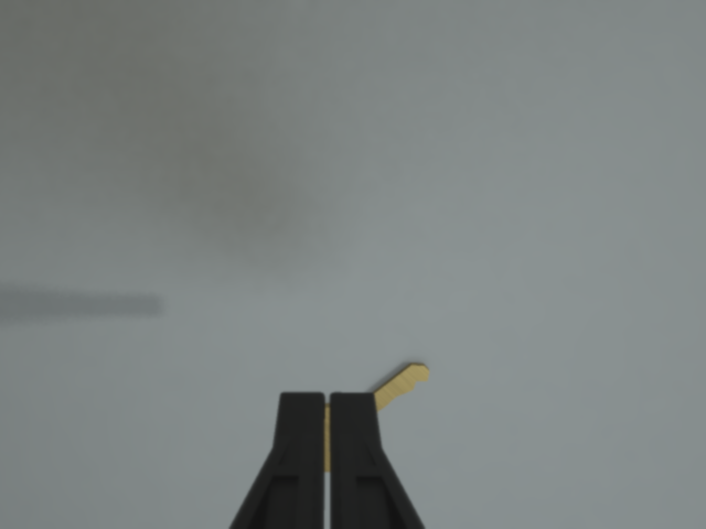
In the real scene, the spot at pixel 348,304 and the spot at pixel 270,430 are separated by 5.6 centimeters, point to point.
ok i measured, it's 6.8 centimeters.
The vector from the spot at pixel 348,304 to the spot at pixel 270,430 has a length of 6.8 centimeters.
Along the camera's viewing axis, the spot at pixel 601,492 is 26.3 centimeters out.
